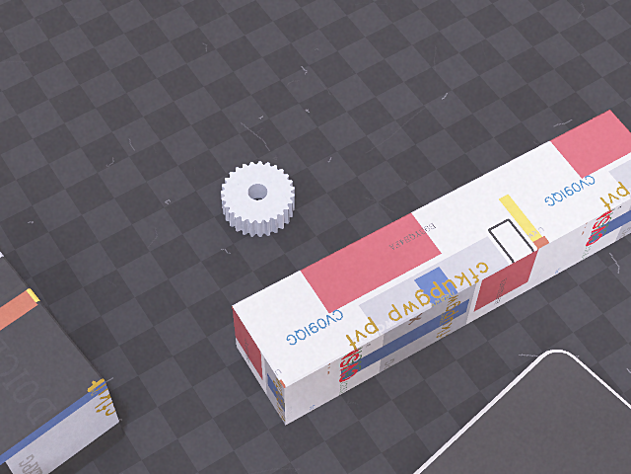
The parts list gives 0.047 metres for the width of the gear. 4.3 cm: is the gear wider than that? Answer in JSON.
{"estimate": true}
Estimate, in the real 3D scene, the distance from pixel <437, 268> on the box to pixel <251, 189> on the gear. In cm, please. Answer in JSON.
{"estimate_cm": 14.8}
